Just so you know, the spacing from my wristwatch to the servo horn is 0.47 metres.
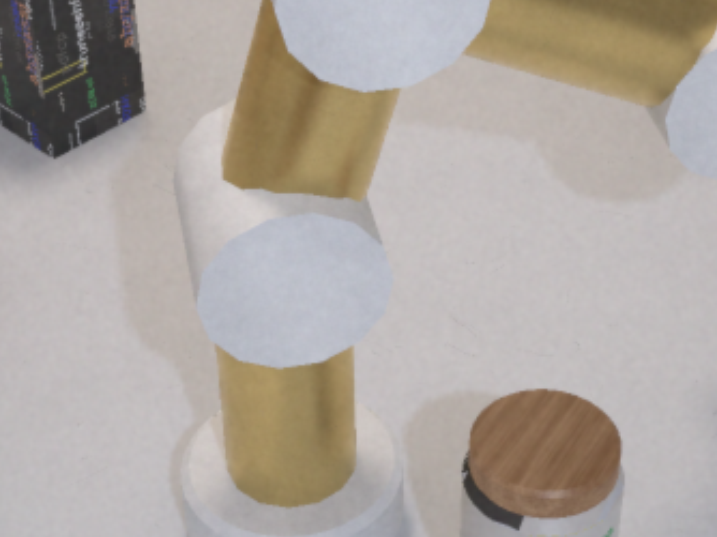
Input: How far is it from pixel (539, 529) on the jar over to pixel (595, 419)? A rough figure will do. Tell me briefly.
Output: Just about 0.05 metres.
